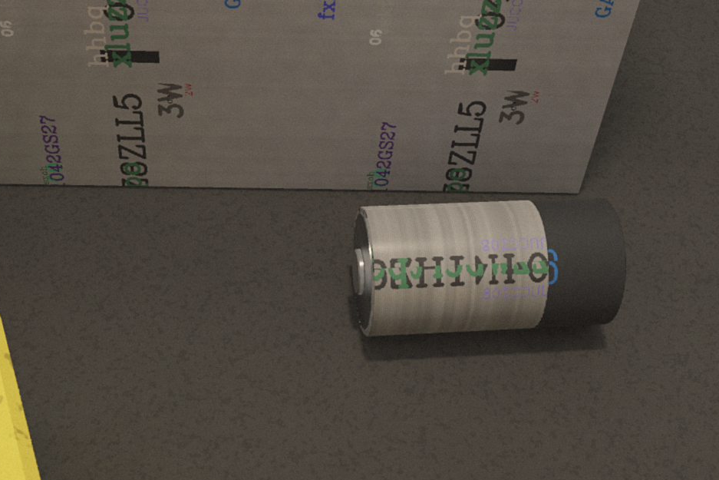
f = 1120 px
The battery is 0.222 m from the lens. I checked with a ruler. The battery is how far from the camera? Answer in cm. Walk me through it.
Distance from the camera = 22.2 cm (your figure)
No estimate is needed, so the answer is 22.2 cm.
